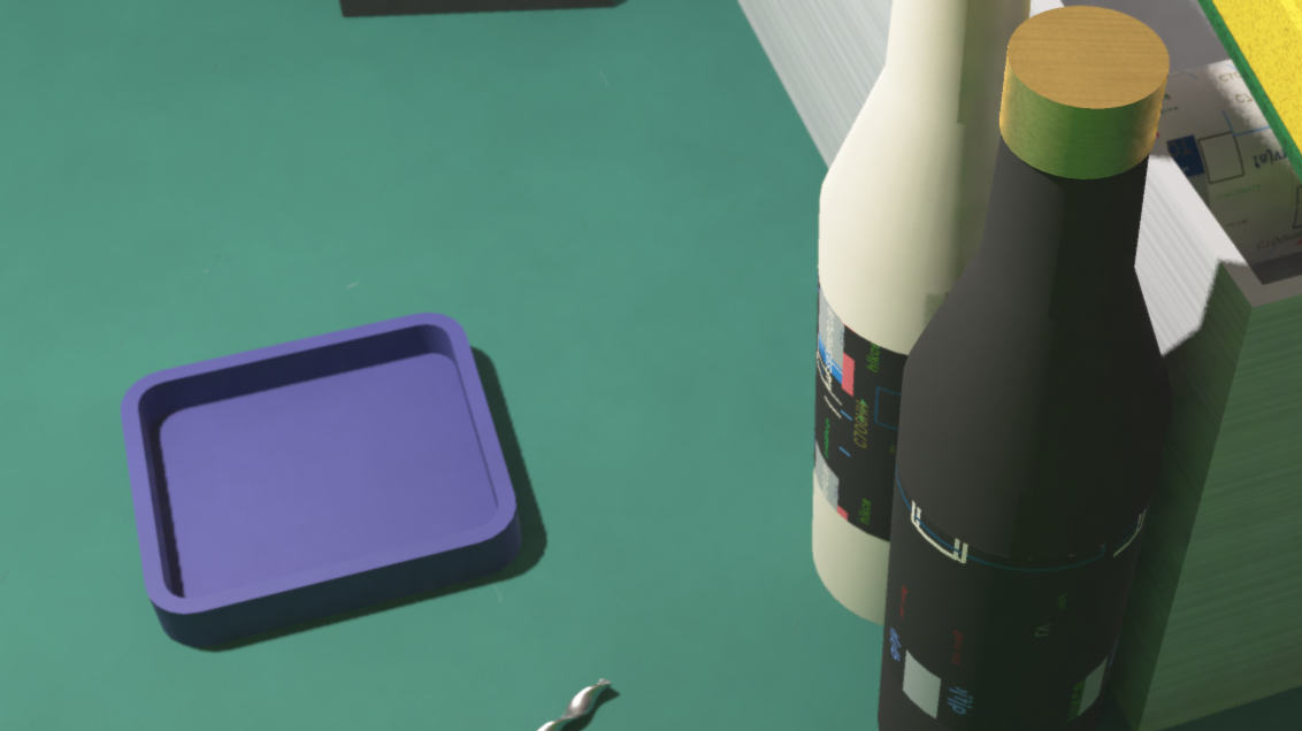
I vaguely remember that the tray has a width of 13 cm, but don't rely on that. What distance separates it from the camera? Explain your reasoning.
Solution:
True span ≈ 10.6 cm
Edge pixels: (136, 520), (495, 430)
Span in pixels = √((495 − 136)² + (520 − 430)²) = 370 px
Focal length ≈ 1940 px
Distance = focal length × true span / span in pixels = 1940 × 10.6 / 370 = 55.6 cm
